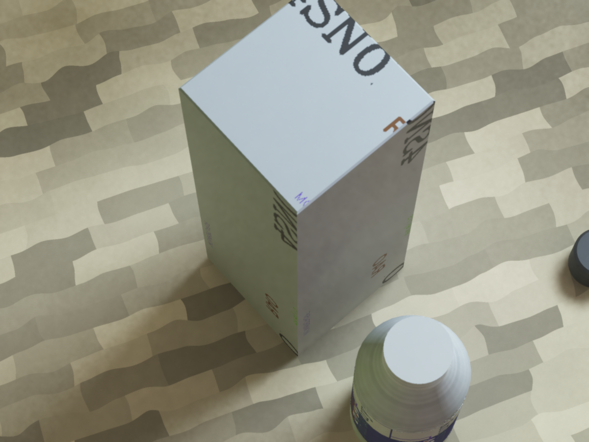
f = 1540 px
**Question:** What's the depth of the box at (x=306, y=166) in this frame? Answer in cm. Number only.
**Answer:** 59.2

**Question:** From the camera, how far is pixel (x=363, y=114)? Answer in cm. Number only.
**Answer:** 59.9

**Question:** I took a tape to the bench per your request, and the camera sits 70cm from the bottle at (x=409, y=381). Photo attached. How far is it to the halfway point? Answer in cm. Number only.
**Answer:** 35

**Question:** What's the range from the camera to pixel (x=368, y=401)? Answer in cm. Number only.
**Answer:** 73.2

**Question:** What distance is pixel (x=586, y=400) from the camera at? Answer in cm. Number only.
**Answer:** 81.9

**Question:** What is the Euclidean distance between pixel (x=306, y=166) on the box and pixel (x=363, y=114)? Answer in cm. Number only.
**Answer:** 3.3

